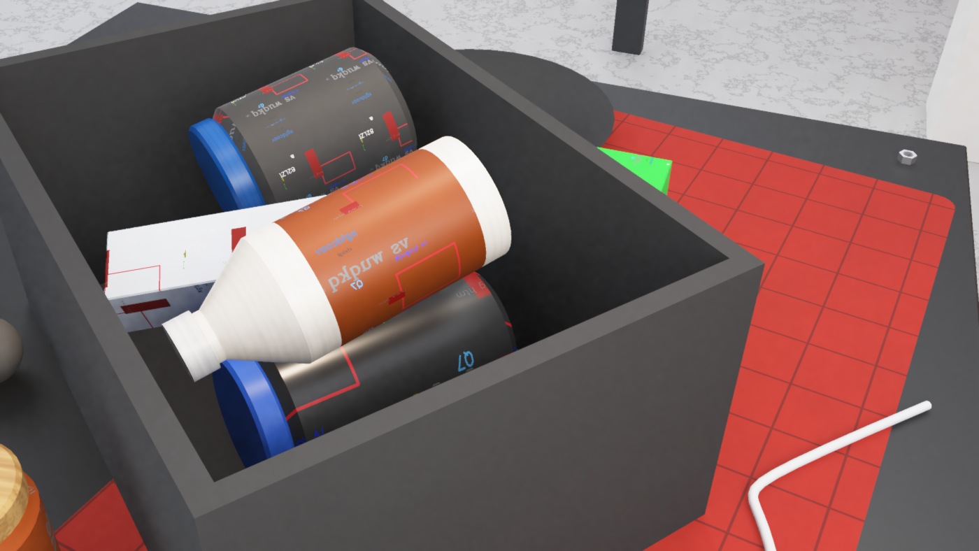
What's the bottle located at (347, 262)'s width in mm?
65 mm
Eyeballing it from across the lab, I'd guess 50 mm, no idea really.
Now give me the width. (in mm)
65 mm
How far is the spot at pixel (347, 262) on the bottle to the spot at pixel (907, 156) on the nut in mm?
581 mm
